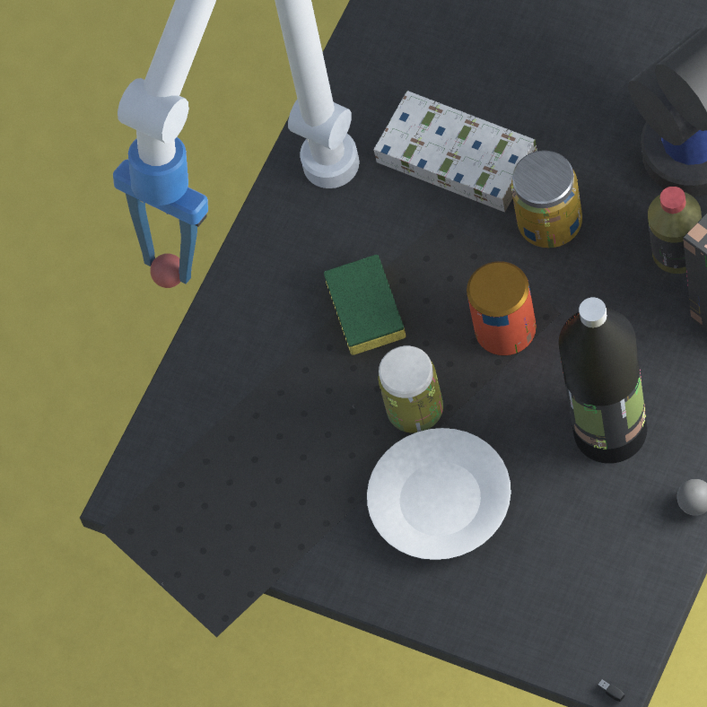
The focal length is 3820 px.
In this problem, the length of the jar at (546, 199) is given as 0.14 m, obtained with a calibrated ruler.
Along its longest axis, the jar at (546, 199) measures 0.14 m.
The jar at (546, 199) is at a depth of 5.15 m.
